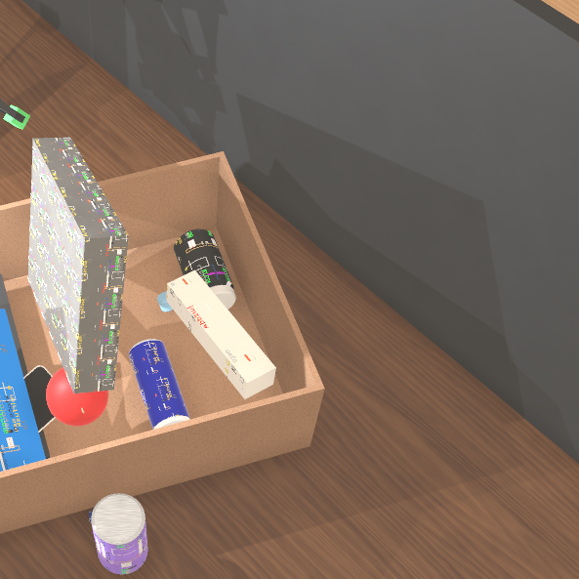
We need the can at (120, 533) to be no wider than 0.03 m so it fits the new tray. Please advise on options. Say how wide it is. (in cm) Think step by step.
Depth ≈ 126.7 cm
Edges: (94, 539), (146, 528)
Apparent size = √((146 - 94)² + (539 - 528)²) = 53 px
Focal length ≈ 1050 px
Physical size = depth × apparent size / focal length = 126.7 × 53 / 1050 = 6.4 cm
